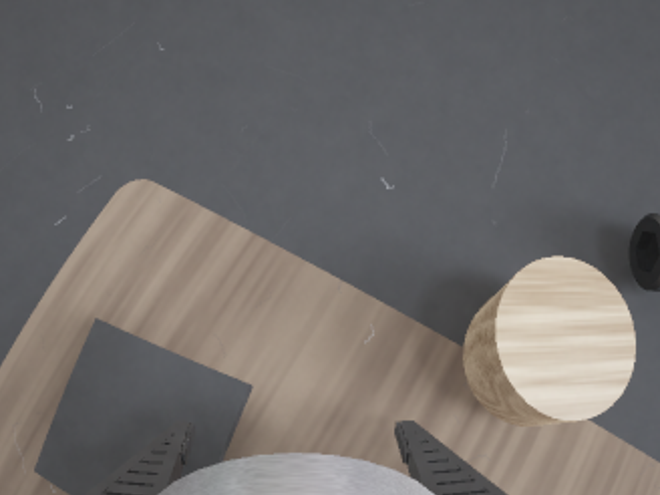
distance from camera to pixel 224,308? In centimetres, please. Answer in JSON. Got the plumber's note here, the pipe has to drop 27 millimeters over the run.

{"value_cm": 16.2}

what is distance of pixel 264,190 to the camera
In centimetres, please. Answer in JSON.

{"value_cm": 18.3}

